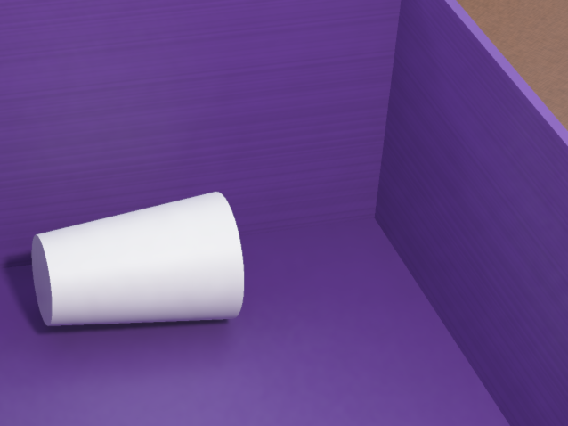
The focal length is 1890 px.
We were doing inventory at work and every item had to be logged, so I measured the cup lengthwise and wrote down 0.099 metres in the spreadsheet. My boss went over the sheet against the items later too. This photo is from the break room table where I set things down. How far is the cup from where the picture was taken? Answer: Roughly 0.874 metres
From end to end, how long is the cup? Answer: 0.099 metres
